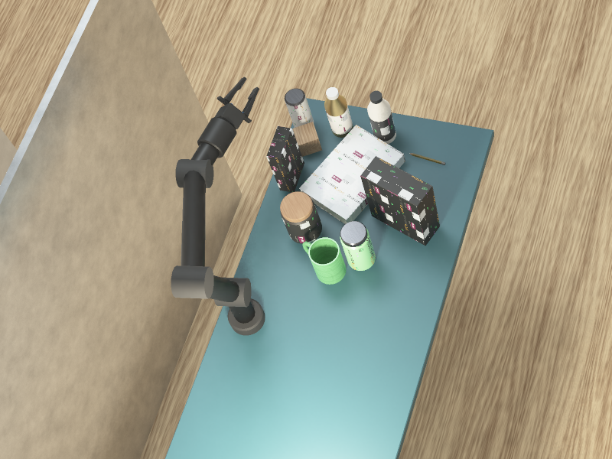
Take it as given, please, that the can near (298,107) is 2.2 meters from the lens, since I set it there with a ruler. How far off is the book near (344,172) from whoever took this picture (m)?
2.19 meters
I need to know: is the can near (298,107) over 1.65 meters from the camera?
Yes
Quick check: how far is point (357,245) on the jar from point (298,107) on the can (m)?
0.32 meters
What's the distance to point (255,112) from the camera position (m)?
2.93 meters
